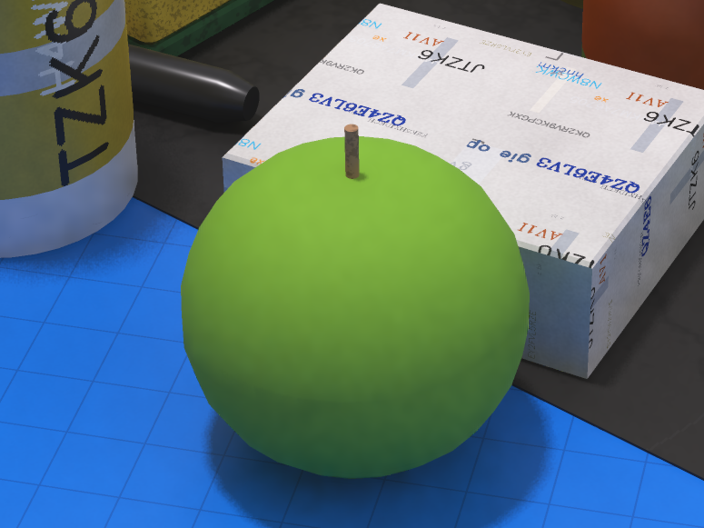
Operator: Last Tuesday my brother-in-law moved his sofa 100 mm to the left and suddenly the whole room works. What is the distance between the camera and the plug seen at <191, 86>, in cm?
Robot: 58.3
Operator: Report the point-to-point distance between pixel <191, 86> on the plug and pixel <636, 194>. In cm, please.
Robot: 11.9
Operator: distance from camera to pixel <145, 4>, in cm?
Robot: 59.6
